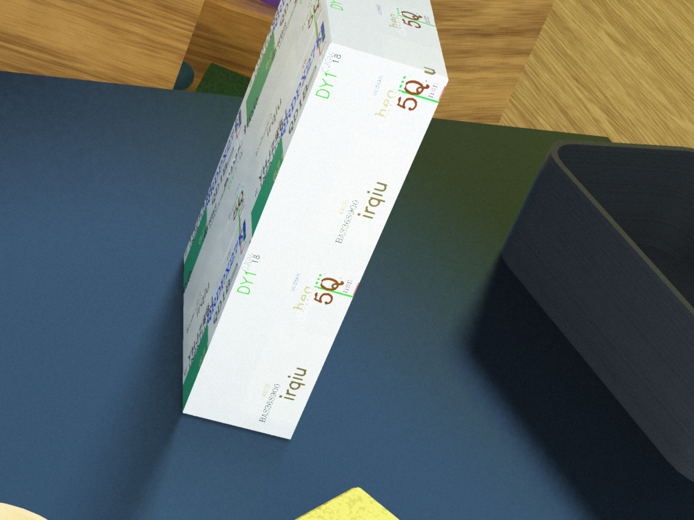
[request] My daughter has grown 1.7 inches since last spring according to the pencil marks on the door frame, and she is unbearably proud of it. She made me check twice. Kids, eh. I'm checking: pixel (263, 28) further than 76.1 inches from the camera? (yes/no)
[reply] Yes
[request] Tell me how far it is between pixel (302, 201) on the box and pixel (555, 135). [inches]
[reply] 21.1 inches
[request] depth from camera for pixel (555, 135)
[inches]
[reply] 56 inches
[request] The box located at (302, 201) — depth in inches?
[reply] 36.2 inches
